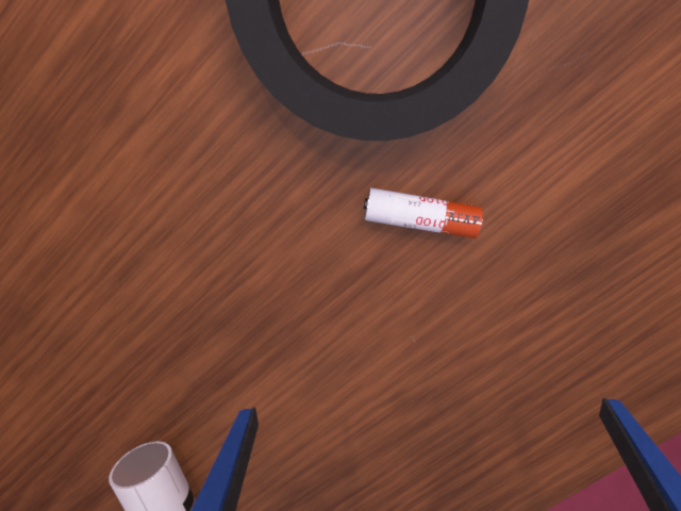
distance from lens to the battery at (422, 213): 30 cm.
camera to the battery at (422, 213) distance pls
30 cm
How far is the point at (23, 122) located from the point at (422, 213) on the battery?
24 cm
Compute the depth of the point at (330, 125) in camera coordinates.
27 cm
